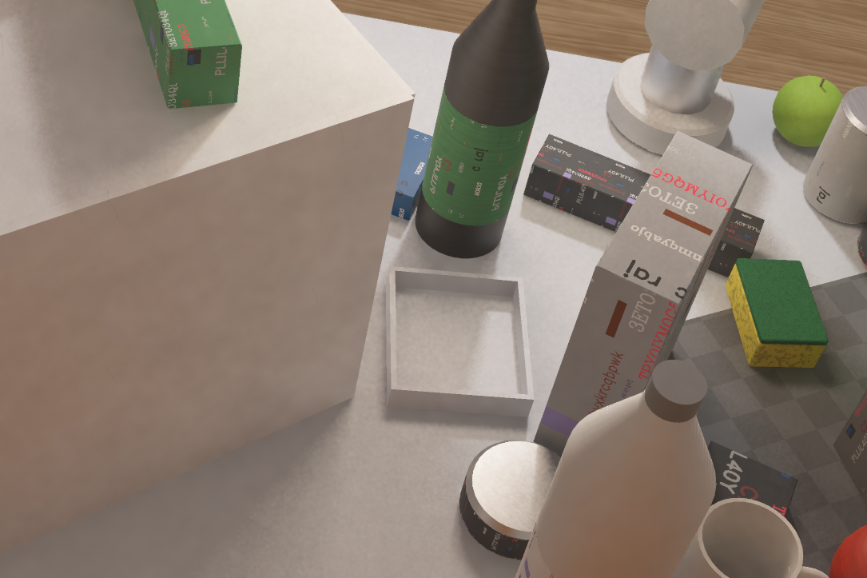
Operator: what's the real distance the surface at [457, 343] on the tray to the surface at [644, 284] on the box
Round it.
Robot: I'd say 25 centimetres.
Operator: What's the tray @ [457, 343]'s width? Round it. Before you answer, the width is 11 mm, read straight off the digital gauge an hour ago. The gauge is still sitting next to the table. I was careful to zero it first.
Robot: 11 mm can't be right. It looks like about 11 centimetres.
